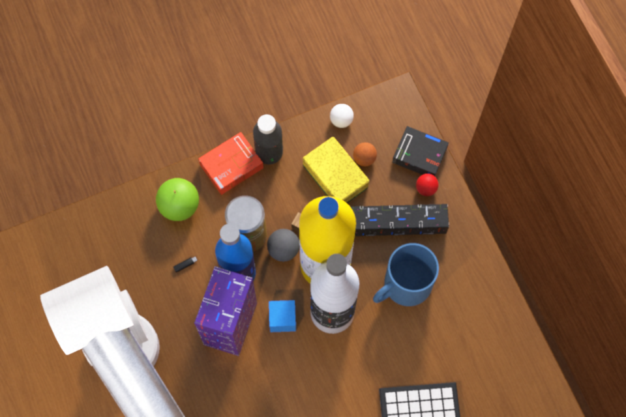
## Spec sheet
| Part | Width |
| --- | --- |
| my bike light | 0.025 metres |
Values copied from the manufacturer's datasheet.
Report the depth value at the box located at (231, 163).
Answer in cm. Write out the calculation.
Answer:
True span: about 9.4 cm
Opposite edges: (208, 177), (252, 149)
Span in pixels = sqrt((252 - 208)^2 + (177 - 149)^2) = 52 px
Focal length: about 1090 px
Depth = focal length * true span / span in pixels = 1090 * 9.4 / 52 = 197.0 cm
